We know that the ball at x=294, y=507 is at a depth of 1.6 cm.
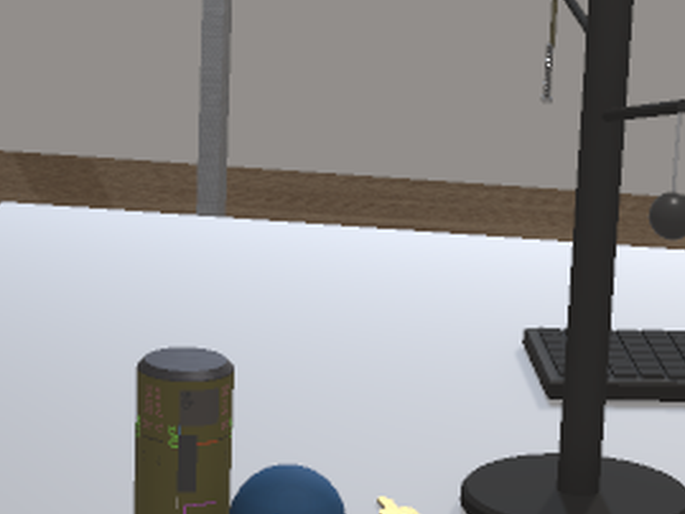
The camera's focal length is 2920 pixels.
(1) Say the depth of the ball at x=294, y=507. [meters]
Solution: That 1.6 cm doesn't fit this picture. I'd estimate 1.61 metres.
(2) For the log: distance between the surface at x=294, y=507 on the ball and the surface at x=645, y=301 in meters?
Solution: 0.7 metres
